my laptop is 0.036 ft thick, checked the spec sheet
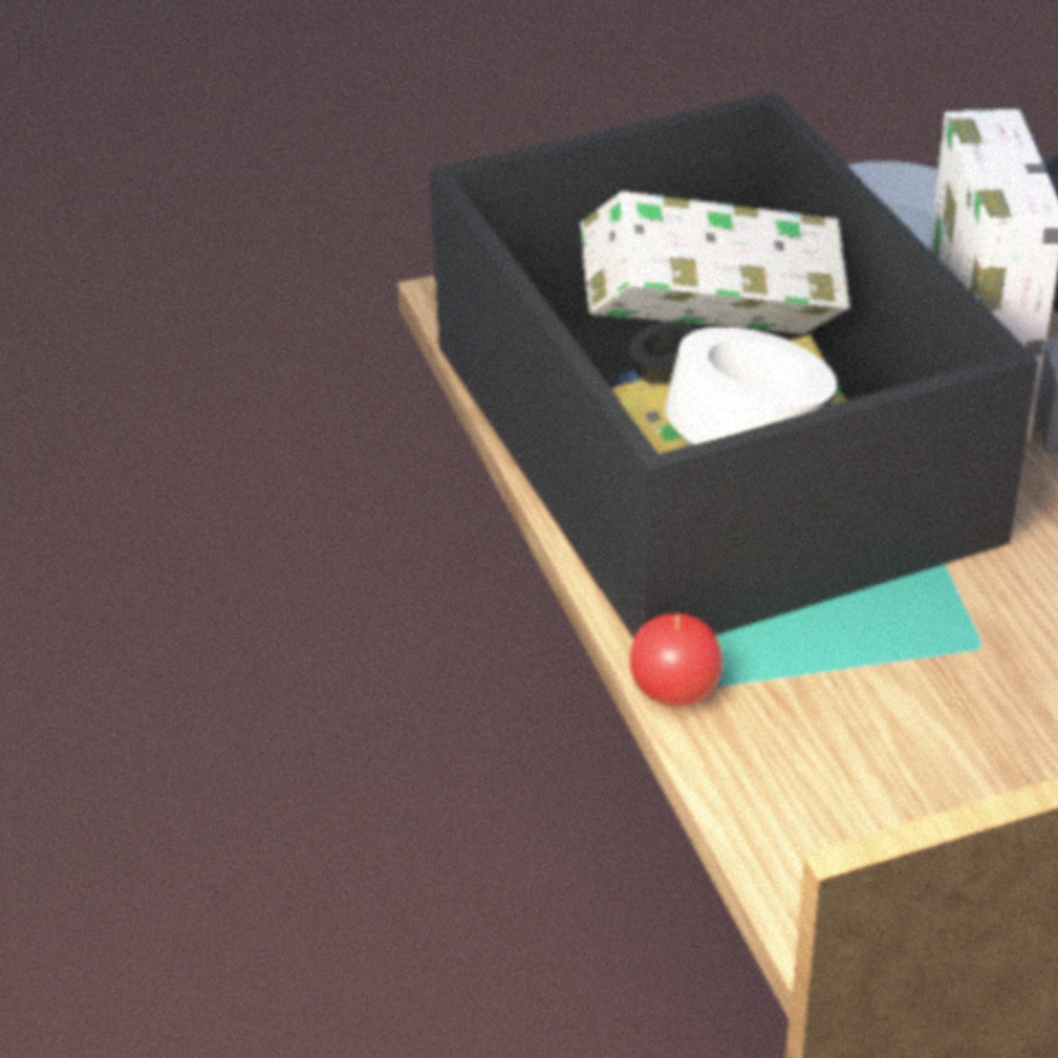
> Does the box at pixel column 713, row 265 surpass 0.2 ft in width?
yes
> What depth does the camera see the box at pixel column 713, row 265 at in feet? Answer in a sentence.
The z-distance from the camera to the box at pixel column 713, row 265 is 5.7 ft.
